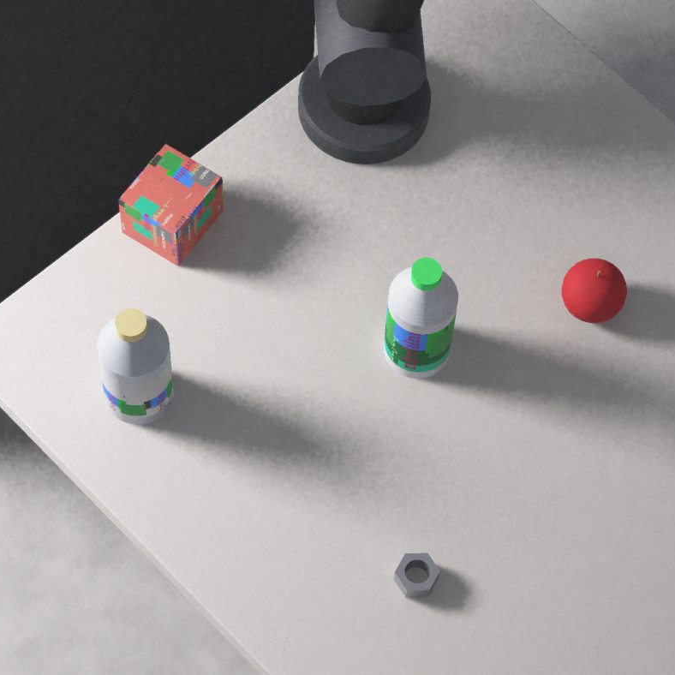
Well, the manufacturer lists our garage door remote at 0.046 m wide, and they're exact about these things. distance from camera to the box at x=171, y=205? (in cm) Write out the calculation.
Physical span ≈ 9.2 cm
Endpoints: (137, 177), (205, 232)
Span in pixels = √((205 − 137)² + (232 − 177)²) = 87 px
Focal length ≈ 2320 px
Distance from the camera = focal length × physical span / span in pixels = 2320 × 9.2 / 87 = 245.3 cm
